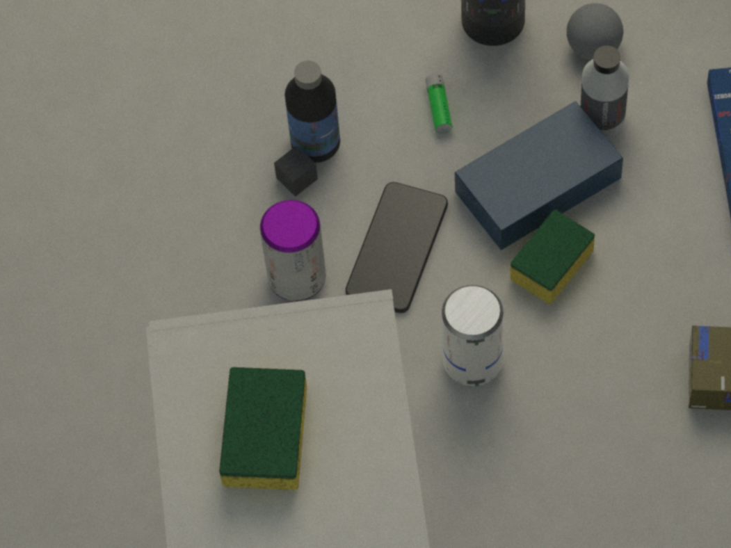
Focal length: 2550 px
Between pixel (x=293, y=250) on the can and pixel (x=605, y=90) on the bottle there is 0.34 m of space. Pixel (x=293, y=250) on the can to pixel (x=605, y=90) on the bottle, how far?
0.34 m

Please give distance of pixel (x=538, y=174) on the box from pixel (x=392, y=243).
0.15 m

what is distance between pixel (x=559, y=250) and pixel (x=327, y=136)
0.25 m

